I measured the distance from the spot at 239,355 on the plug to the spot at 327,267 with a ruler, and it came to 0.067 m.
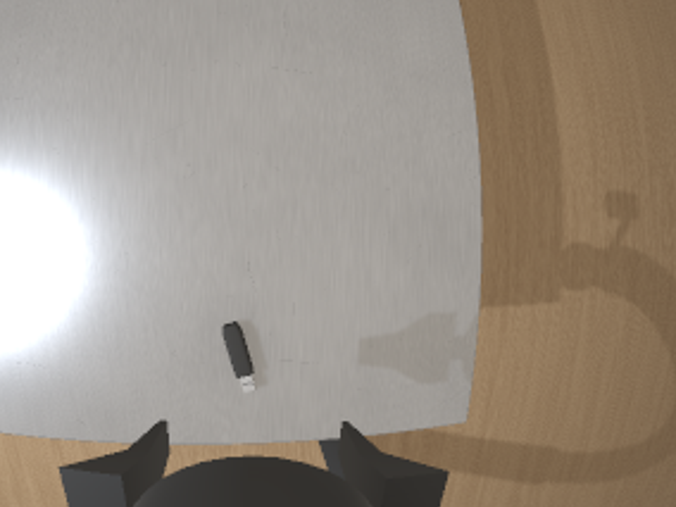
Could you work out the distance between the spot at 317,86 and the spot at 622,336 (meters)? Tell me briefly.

1.166 m

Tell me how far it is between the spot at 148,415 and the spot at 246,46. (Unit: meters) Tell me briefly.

I get 0.22 m.

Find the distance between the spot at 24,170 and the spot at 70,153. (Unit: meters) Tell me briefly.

0.031 m

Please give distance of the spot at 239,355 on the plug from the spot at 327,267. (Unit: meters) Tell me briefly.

0.067 m

